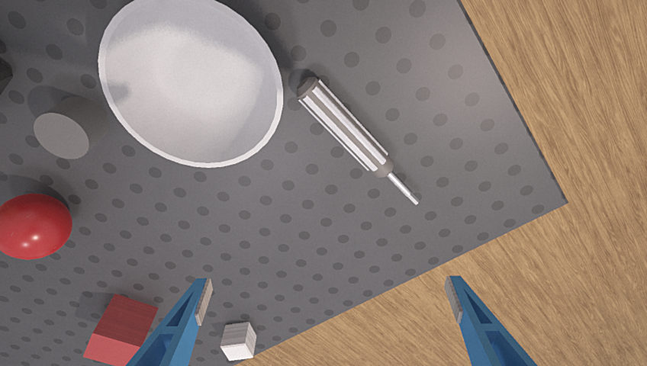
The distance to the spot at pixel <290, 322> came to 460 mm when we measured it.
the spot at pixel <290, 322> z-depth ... 460 mm
